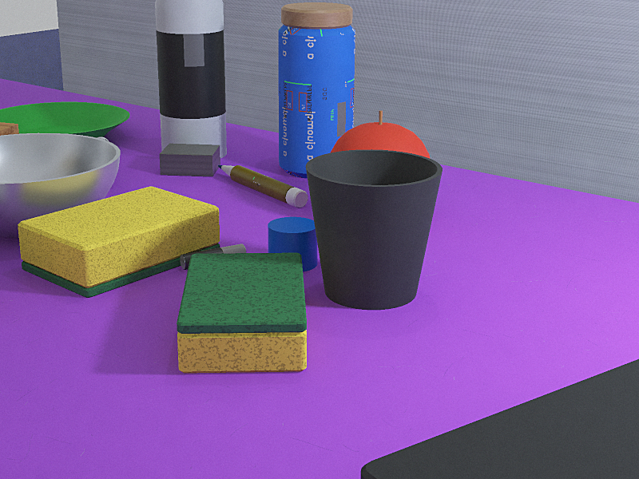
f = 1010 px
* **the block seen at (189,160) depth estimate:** 86.7 cm
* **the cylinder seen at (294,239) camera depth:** 65.5 cm
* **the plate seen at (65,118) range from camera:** 103.4 cm
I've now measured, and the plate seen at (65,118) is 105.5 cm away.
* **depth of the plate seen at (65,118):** 105.5 cm
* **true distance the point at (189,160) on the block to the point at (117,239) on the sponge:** 25.6 cm
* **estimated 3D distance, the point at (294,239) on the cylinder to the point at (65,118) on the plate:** 47.6 cm
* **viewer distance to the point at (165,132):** 93.5 cm
